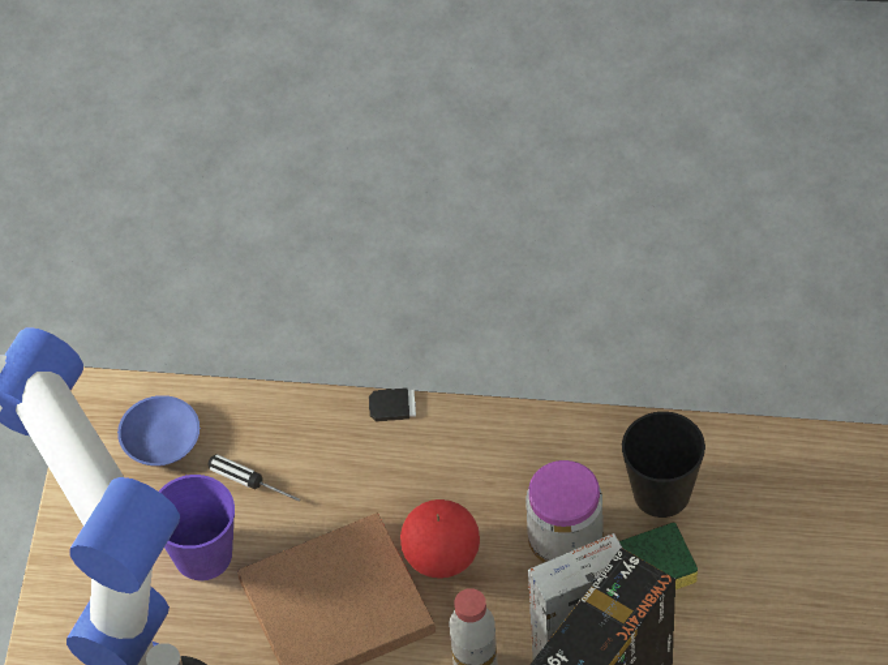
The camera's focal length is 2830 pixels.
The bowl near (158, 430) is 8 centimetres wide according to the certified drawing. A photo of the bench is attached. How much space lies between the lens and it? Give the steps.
Physical size = 8.0 cm, as given
Edge pixels: (118, 430), (198, 430)
Apparent size = 198 - 118 = 80 px
Distance = focal length * physical size / apparent size = 2830 * 8.0 / 80 = 283.0 cm
